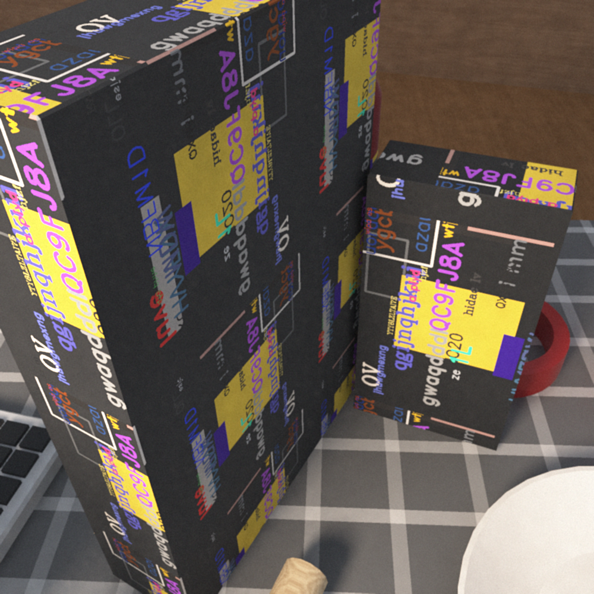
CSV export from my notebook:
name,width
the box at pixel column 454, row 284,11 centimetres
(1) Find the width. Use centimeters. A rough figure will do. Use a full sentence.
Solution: The box at pixel column 454, row 284 has a width of 11 centimetres.
